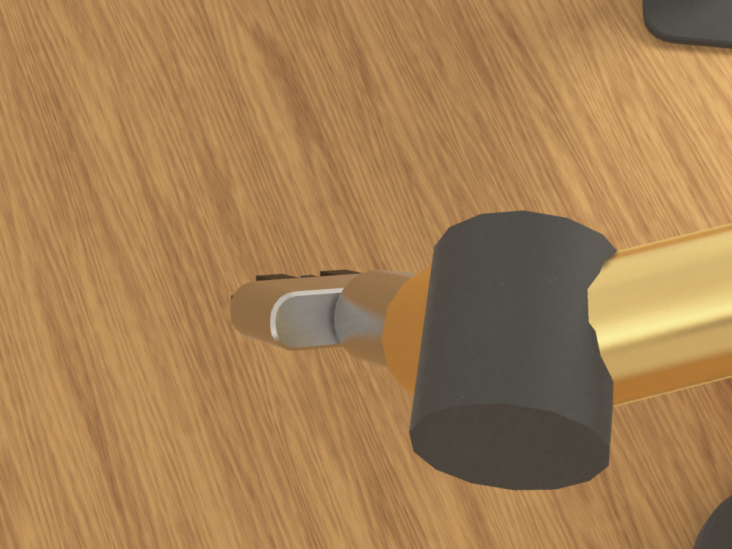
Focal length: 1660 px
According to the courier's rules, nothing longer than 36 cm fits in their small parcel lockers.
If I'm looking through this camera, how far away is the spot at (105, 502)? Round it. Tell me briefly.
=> Roughly 125 cm.
